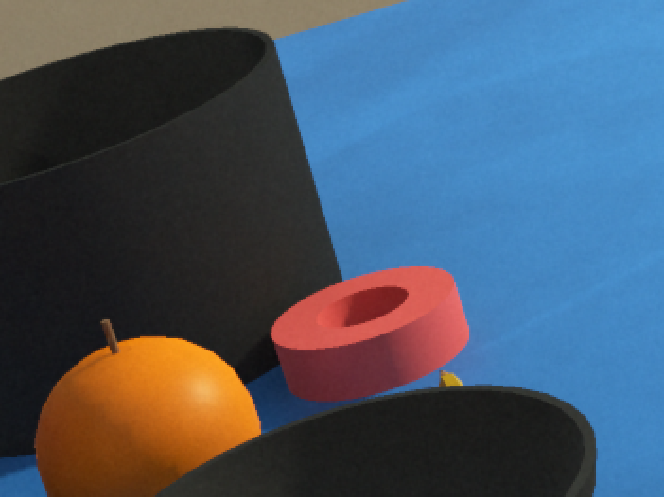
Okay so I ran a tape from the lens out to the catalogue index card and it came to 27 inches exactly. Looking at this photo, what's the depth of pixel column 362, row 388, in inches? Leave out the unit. 29.5
